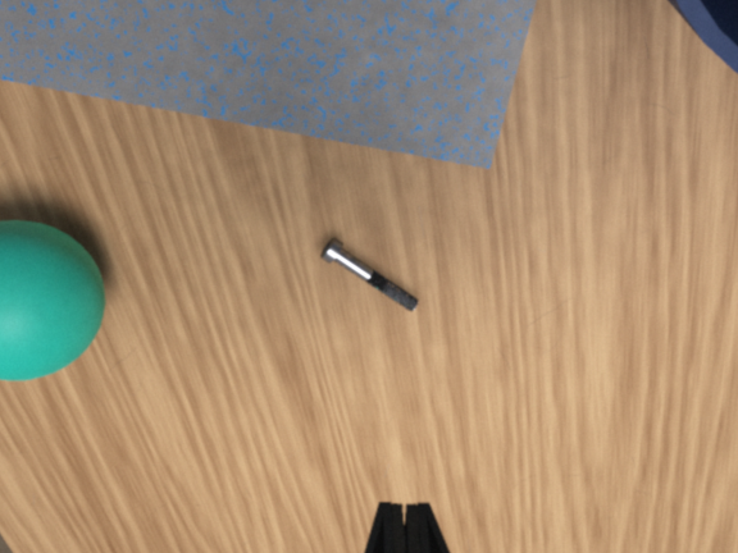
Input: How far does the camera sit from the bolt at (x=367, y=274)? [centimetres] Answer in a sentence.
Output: The bolt at (x=367, y=274) is at a depth of 25 centimeters.
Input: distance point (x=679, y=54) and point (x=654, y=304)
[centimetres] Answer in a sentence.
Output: The Euclidean distance from point (x=679, y=54) to point (x=654, y=304) measures 9.2 centimeters.
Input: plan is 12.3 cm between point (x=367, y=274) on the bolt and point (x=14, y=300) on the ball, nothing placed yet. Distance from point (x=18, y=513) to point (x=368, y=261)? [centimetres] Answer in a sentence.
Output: Measured point to point, point (x=368, y=261) and point (x=18, y=513) are 23.2 centimeters apart.
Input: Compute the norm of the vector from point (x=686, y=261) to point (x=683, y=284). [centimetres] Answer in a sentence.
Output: The Euclidean distance from point (x=686, y=261) to point (x=683, y=284) measures 1 centimeter.
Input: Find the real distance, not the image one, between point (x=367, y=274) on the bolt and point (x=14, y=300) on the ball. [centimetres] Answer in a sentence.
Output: A string stretched from point (x=367, y=274) on the bolt to point (x=14, y=300) on the ball would measure 11.8 centimeters.
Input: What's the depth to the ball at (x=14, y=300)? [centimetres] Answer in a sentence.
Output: The ball at (x=14, y=300) is at a depth of 21.3 centimeters.
